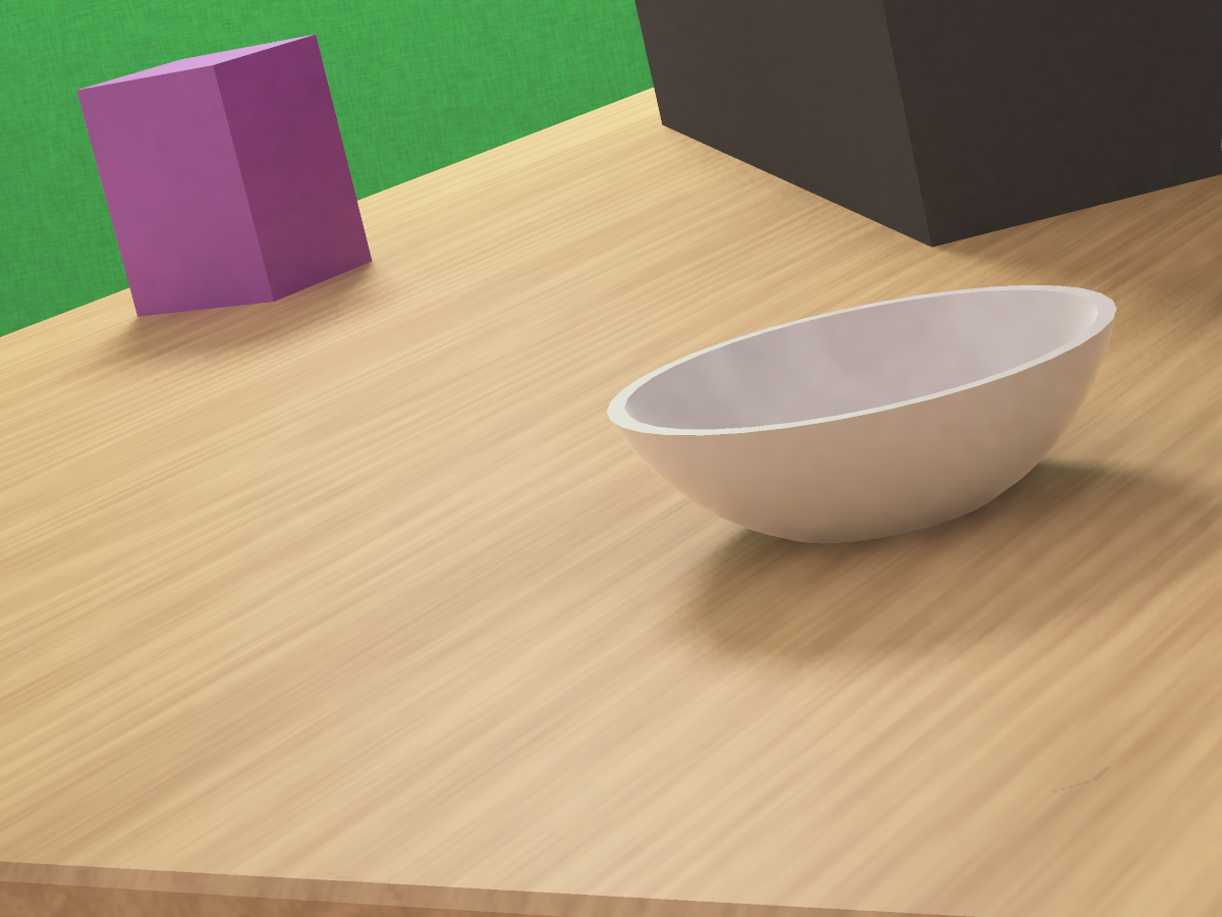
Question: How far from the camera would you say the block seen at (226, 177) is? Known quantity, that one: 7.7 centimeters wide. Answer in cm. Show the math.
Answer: True size ≈ 7.7 cm, as given
Edge pixels: (109, 209), (344, 151)
Size in pixels = √((344 − 109)² + (209 − 151)²) = 242 px
Focal length ≈ 2750 px
Depth = focal length × true size / size in pixels = 2750 × 7.7 / 242 = 87.5 cm
